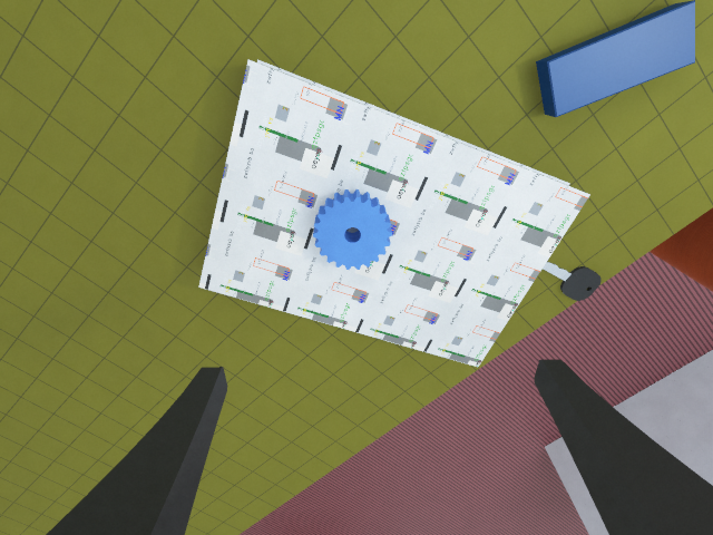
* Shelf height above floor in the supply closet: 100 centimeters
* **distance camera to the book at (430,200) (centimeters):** 26.6
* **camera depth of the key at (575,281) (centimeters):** 32.7
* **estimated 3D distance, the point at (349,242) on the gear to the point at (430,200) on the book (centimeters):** 6.1
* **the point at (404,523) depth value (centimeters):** 156.6
